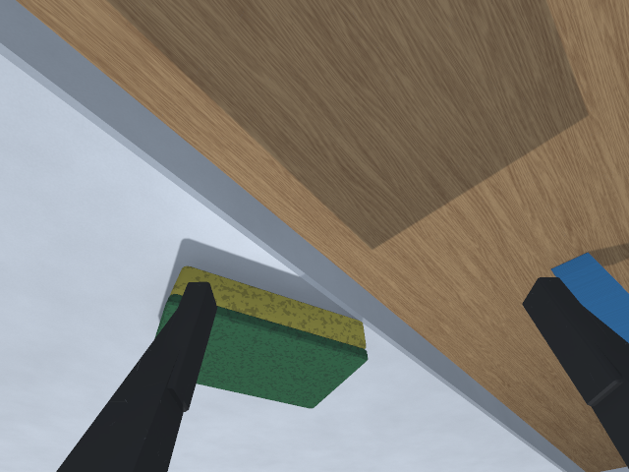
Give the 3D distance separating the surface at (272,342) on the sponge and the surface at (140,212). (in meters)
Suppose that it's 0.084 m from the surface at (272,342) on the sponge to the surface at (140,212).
0.084 m

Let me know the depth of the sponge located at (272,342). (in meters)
Approximately 0.155 m

